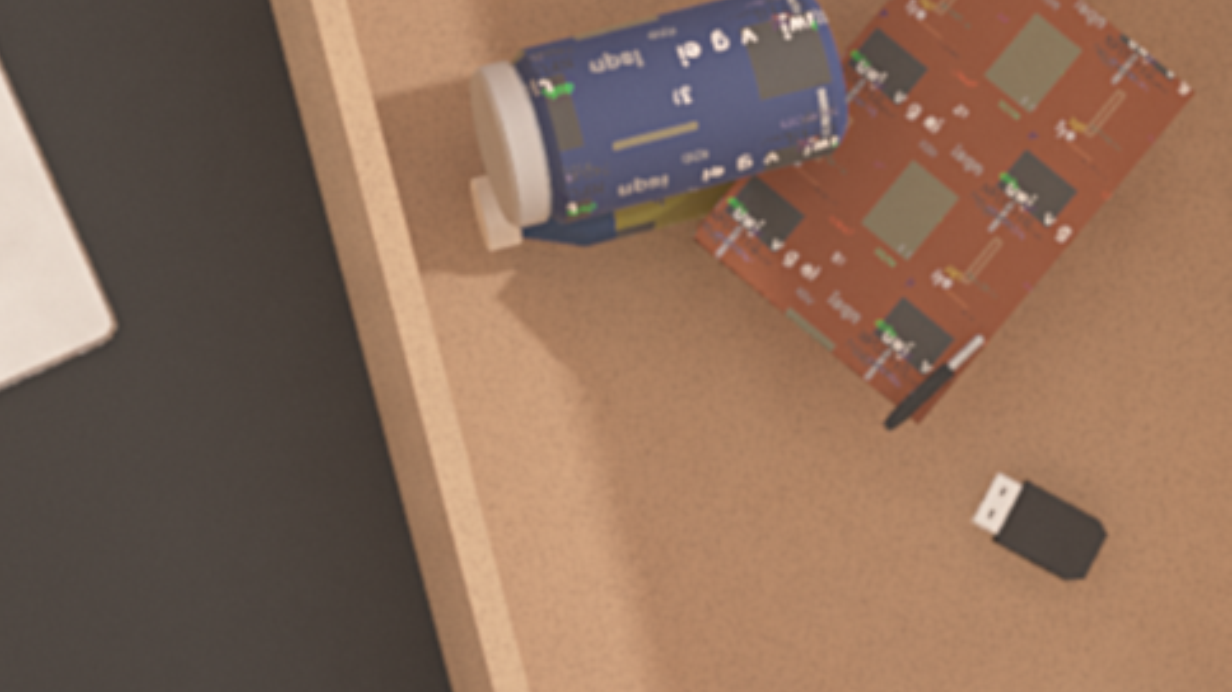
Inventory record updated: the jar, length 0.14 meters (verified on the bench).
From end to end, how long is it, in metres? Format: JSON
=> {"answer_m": 0.14}
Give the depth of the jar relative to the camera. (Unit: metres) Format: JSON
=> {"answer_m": 1.78}
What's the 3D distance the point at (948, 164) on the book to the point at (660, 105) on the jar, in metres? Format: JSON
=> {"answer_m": 0.14}
